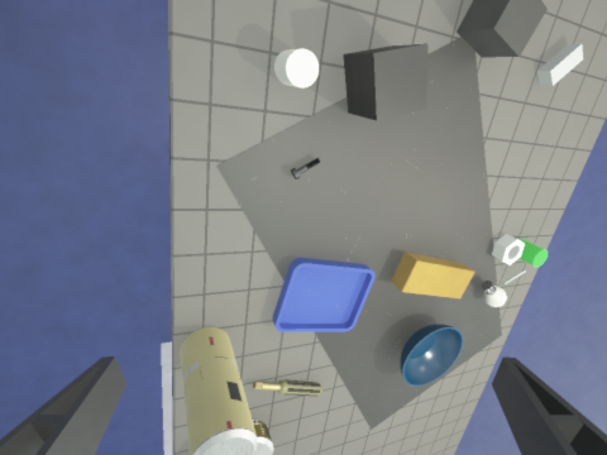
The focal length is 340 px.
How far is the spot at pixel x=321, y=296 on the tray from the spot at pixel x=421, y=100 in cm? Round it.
approximately 25 cm
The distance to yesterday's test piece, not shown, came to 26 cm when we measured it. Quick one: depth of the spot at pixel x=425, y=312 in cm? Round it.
approximately 52 cm
